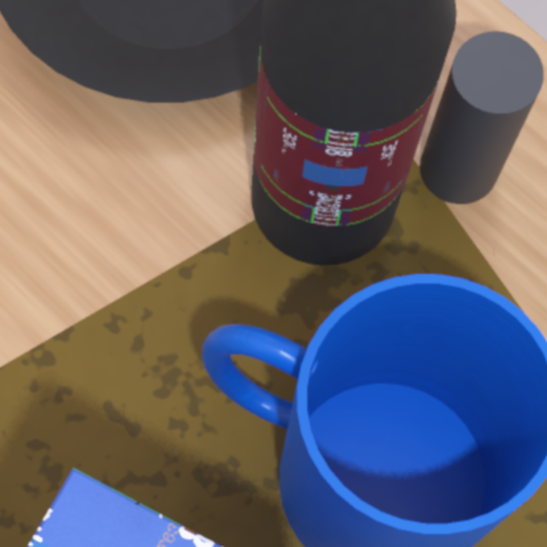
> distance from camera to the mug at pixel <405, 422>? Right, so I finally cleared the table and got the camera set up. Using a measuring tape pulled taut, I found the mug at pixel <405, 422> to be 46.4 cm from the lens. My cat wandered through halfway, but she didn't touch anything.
46.4 cm
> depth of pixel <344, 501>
roughly 35.4 cm
